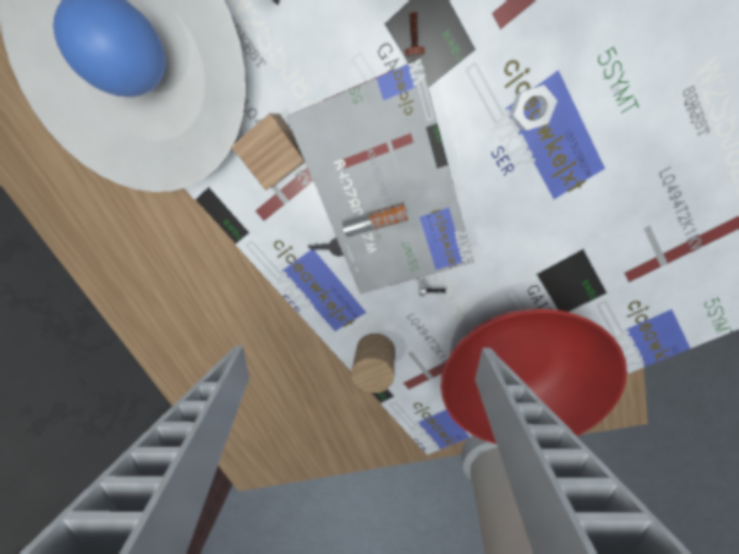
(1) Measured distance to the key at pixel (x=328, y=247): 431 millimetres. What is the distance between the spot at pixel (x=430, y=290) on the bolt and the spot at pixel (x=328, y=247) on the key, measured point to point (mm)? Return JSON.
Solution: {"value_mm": 143}
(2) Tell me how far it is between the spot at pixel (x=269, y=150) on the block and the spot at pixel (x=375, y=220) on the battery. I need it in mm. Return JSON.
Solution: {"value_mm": 137}
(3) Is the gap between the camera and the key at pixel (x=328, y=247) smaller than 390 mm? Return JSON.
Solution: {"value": false}
